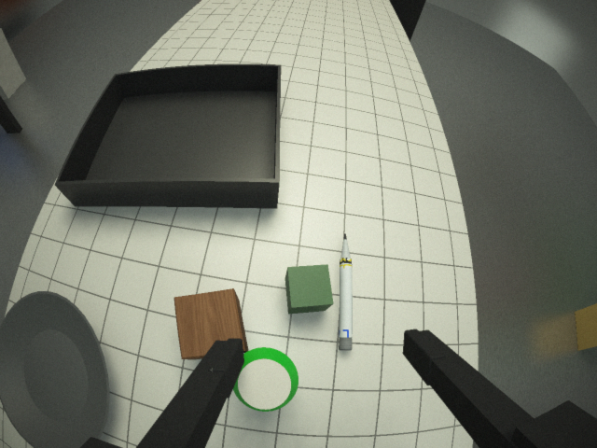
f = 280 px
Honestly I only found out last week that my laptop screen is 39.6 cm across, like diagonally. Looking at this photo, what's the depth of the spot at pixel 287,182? 34.1 cm
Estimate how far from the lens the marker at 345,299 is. 27 cm
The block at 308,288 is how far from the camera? 24.6 cm
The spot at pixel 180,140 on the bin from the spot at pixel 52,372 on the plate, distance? 33.7 cm
